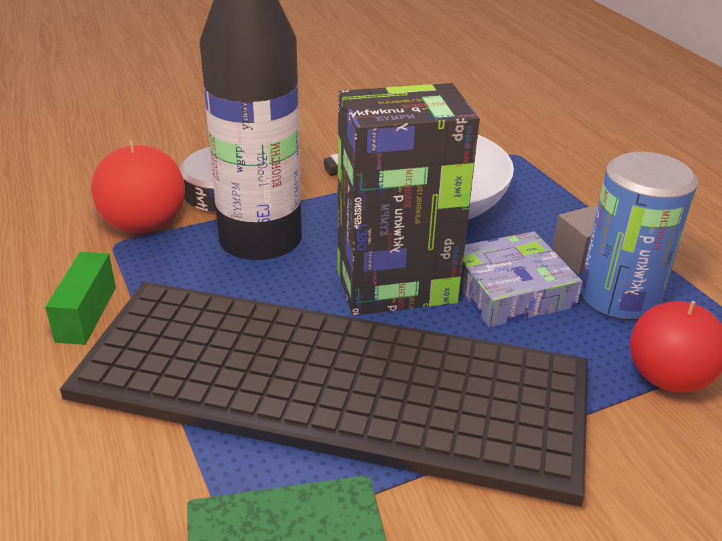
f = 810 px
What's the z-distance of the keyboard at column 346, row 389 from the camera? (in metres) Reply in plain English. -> Close to 0.562m.
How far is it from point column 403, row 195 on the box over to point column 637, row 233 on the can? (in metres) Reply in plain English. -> 0.177m
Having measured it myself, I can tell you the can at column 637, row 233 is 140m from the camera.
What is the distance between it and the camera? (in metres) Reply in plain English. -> It looks closer to 0.606m, so I'd double-check that 140m.
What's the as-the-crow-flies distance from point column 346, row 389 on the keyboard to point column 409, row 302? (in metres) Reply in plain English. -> 0.122m
